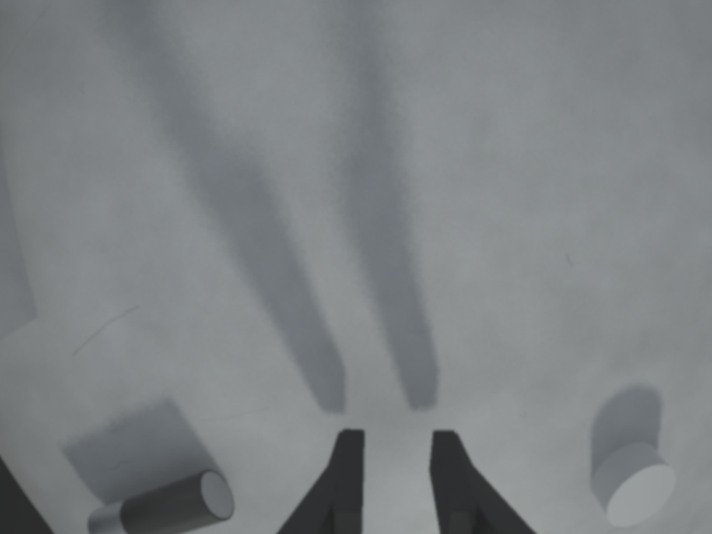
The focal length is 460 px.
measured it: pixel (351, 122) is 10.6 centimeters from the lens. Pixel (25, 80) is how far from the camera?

10.2 centimeters

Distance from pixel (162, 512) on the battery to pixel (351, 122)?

12.4 centimeters

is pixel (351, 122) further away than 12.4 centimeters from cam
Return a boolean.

False

